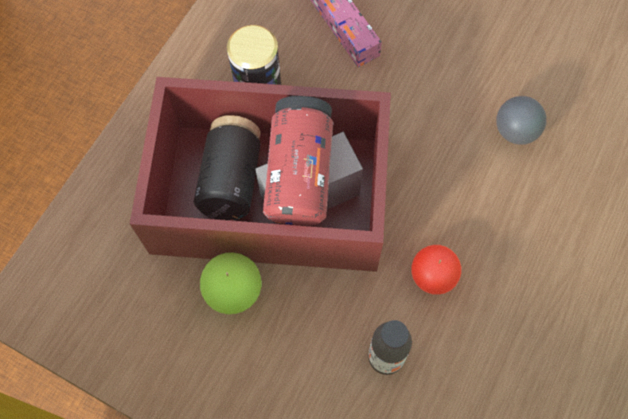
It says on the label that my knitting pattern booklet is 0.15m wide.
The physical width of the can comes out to 0.06m.
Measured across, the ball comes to 0.06m.
